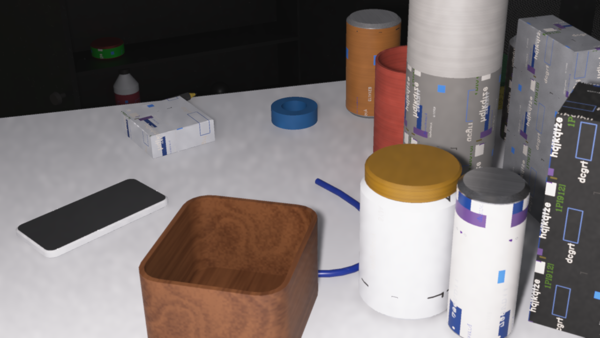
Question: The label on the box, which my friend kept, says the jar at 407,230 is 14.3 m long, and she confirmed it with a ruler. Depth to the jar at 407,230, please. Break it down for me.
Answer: 14.3 m can't be right, so I'll go by the picture.
True size: about 14.3 cm
Opposite edges: (396, 318), (414, 143)
Apparent size = sqrt((414 - 396)^2 + (318 - 143)^2) = 176 px
Focal length: about 840 px
Distance from the camera = focal length * true size / apparent size = 840 * 14.3 / 176 = 68.2 cm
